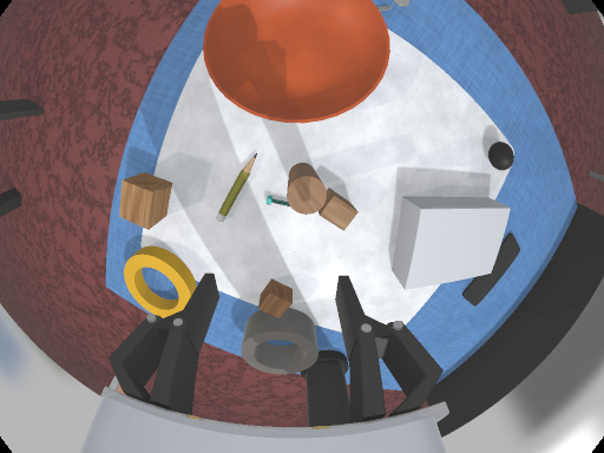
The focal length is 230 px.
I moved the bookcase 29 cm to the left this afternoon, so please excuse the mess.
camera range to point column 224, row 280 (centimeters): 29
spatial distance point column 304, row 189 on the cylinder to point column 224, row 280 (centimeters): 19
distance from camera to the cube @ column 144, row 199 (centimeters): 20
